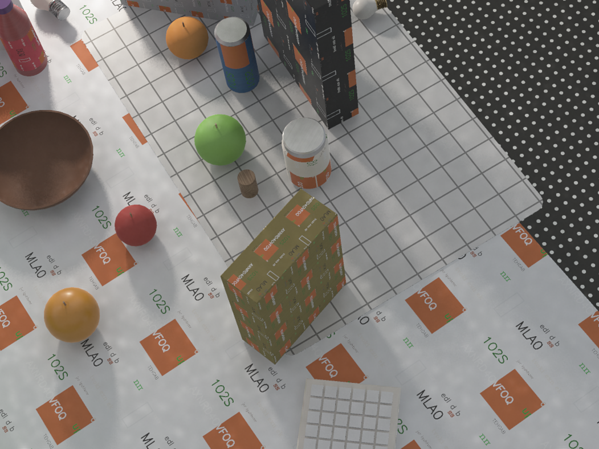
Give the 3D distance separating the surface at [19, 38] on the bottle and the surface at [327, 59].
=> 0.5 m
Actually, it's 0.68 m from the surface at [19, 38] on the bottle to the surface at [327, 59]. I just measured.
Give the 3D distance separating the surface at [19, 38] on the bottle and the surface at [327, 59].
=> 0.68 m
